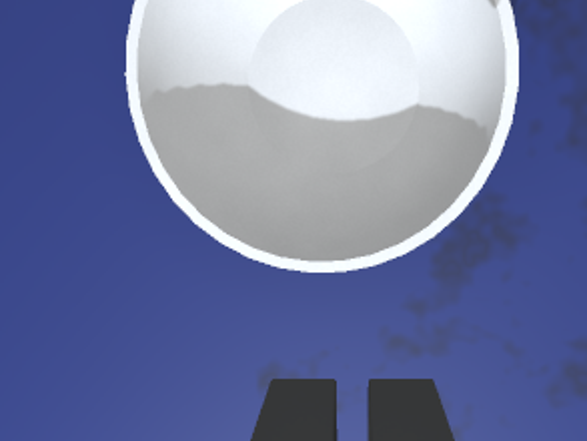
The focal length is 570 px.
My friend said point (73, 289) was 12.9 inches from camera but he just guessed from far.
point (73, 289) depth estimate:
8.1 inches.
